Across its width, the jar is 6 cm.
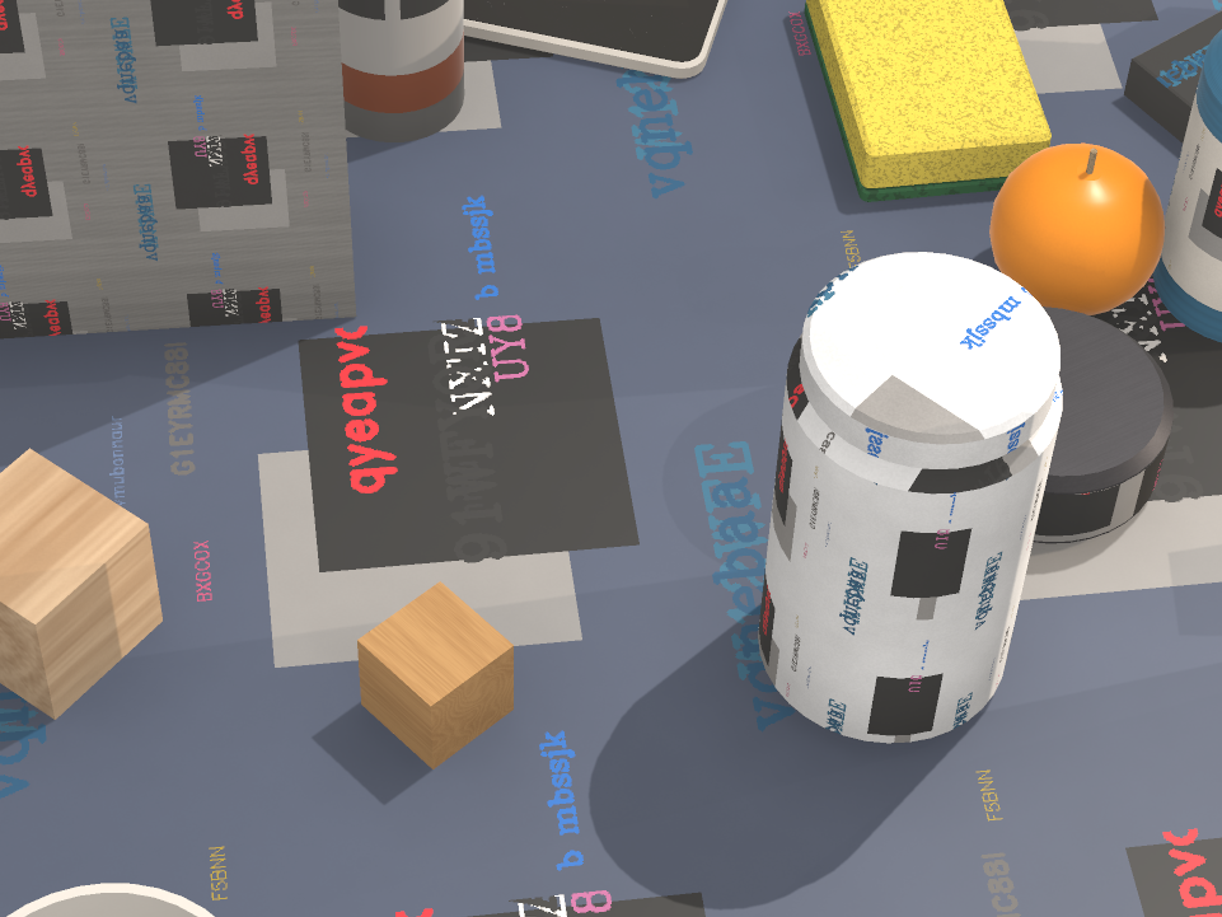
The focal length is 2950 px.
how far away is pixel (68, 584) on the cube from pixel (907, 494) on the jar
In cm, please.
20
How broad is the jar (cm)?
6
